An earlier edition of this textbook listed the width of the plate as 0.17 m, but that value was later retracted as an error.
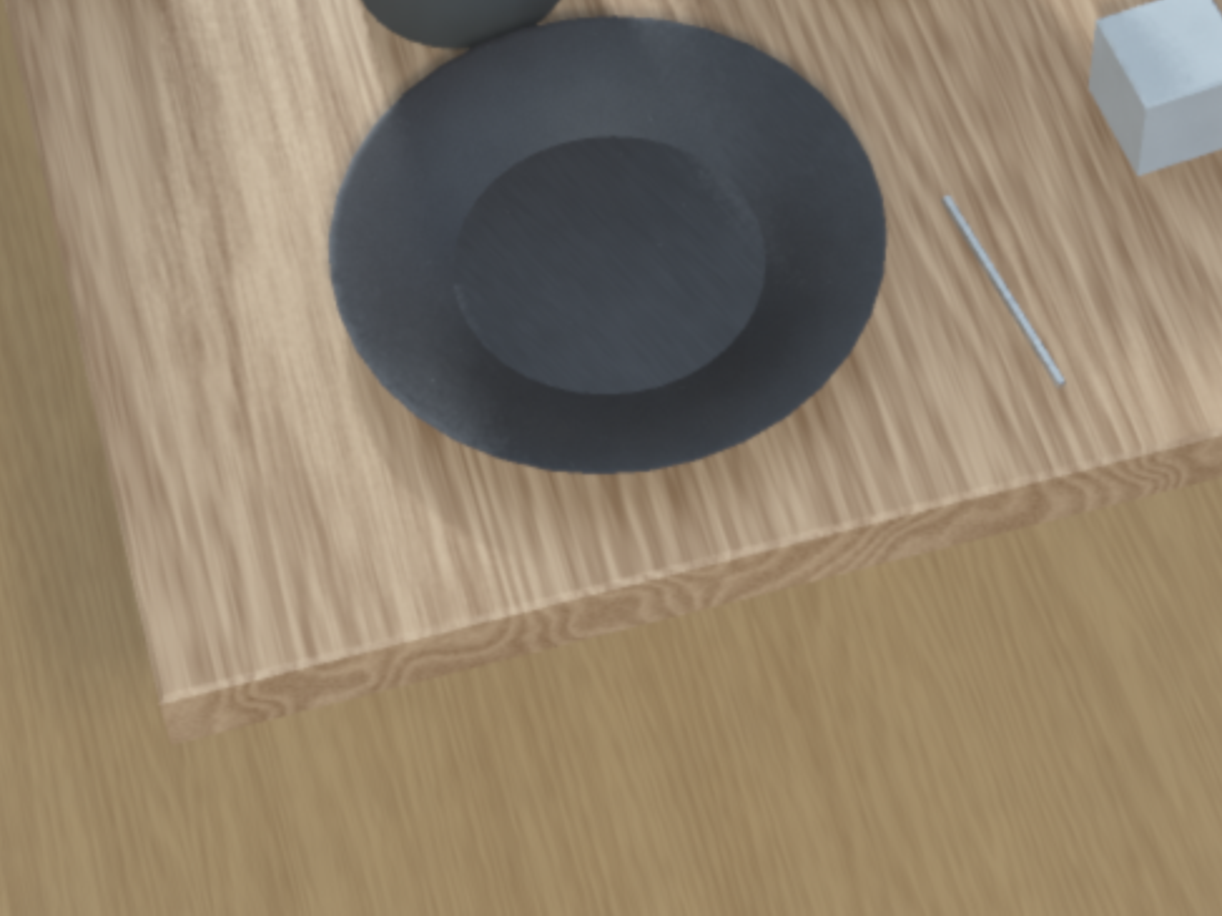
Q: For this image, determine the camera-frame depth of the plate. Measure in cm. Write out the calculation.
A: Physical size: about 17.6 cm
Edge pixels: (329, 244), (884, 244)
Apparent size = 884 - 329 = 555 px
Focal length: about 3820 px
Depth = focal length * physical size / apparent size = 3820 * 17.6 / 555 = 121.1 cm
